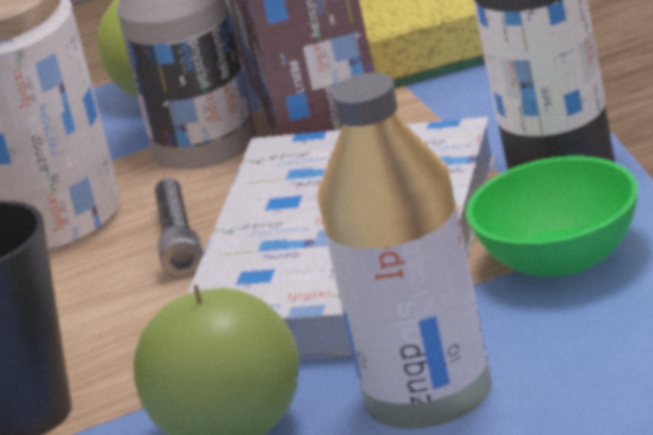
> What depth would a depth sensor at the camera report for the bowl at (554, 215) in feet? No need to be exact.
5 feet
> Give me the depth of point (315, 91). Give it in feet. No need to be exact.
6 feet
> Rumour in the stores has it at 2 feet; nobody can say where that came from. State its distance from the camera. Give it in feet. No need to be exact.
6 feet
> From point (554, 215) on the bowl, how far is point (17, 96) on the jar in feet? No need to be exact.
1 foot
